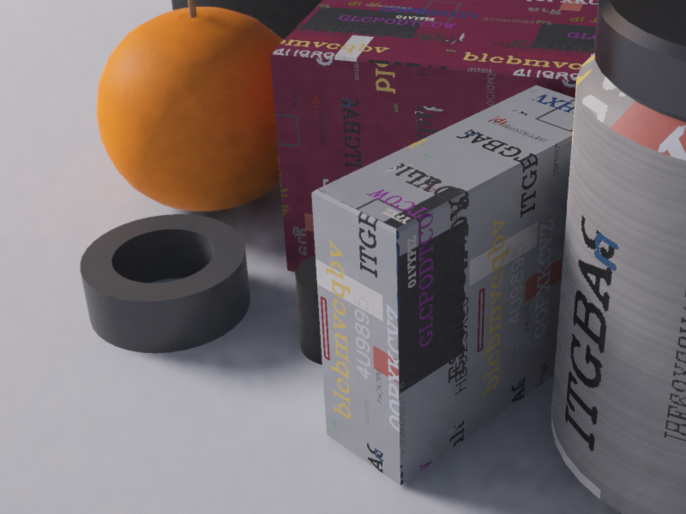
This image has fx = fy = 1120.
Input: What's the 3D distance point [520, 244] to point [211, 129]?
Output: Straight line: 5.1 inches.
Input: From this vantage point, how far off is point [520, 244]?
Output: The camera is 11.1 inches from point [520, 244].
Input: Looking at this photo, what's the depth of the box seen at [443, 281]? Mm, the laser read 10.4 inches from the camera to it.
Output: Based on your figure, 10.4 inches.
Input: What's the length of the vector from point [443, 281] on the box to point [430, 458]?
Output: Straight line: 2.1 inches.
